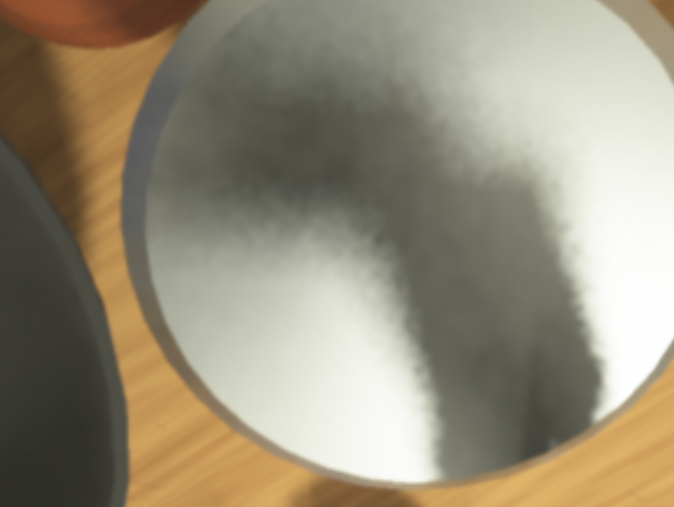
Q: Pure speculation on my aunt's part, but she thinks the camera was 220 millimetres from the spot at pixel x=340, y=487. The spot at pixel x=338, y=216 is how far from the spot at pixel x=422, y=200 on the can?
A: around 10 millimetres
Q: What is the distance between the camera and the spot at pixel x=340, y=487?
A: around 244 millimetres
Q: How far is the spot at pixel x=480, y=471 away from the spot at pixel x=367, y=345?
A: around 23 millimetres
